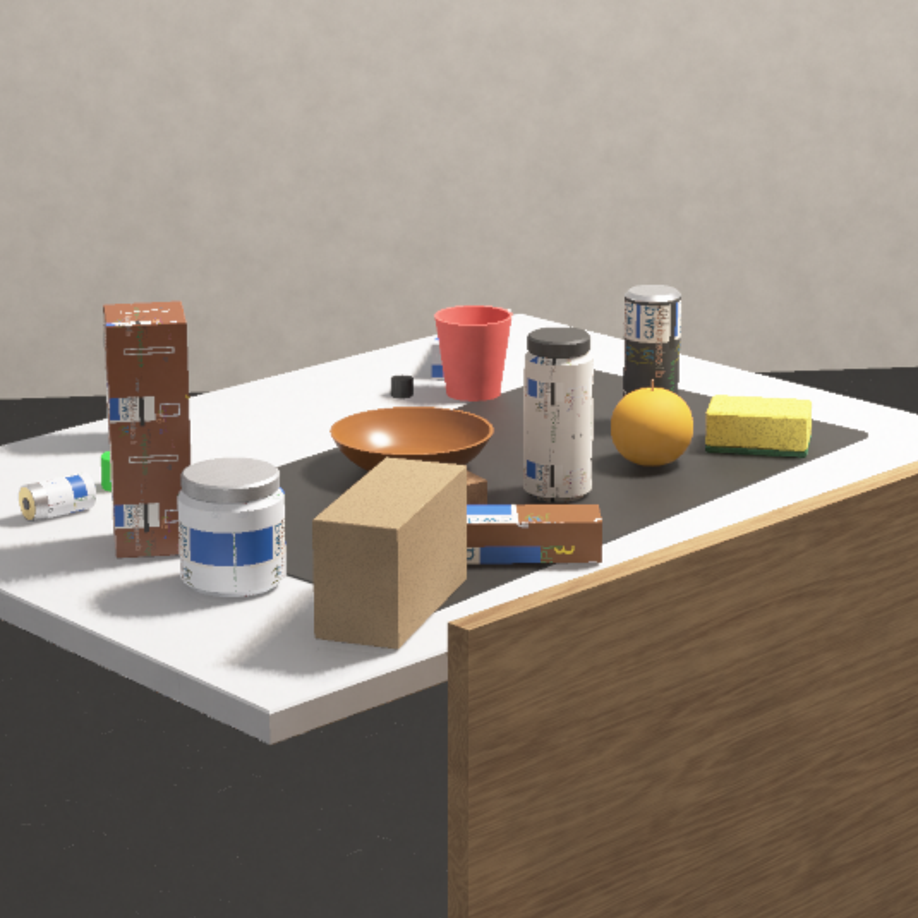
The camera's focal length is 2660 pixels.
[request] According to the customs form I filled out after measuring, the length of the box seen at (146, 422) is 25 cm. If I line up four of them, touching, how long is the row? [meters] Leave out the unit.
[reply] 1
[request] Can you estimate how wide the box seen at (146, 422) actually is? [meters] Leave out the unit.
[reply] 0.08
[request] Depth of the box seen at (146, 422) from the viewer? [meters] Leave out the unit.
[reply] 2.6
